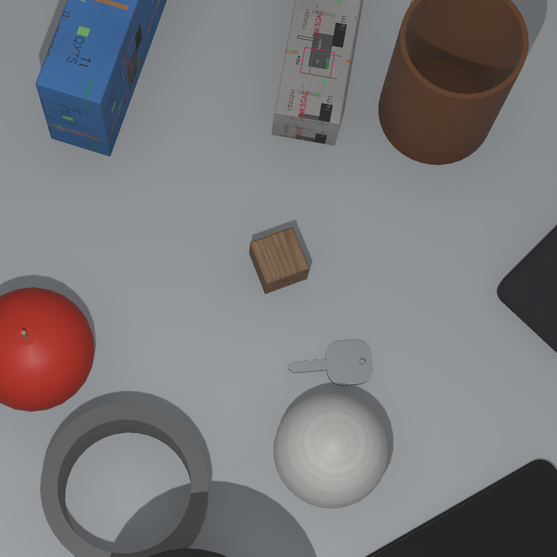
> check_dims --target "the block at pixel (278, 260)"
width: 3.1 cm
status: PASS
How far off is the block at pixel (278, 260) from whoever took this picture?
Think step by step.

True size = 3.1 cm, as given
Edges: (254, 269), (303, 251)
Apparent size = sqrt((303 - 254)^2 + (269 - 251)^2) = 52 px
Focal length: about 1500 px
Depth = focal length * true size / apparent size = 1500 * 3.1 / 52 = 89.4 cm
